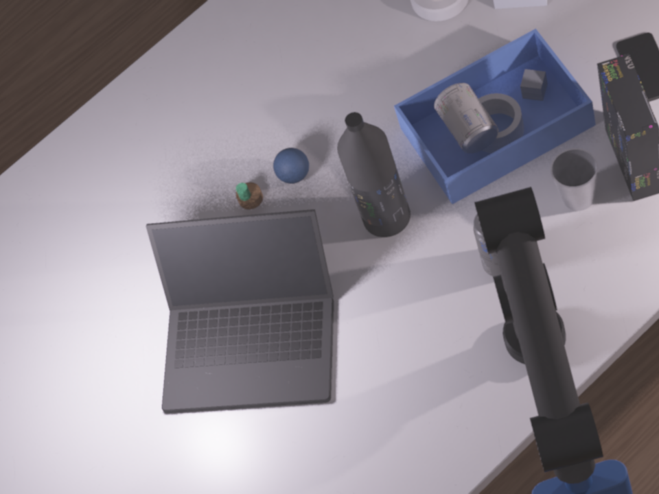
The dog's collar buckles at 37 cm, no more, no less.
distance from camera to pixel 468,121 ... 309 cm.
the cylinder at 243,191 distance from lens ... 320 cm.
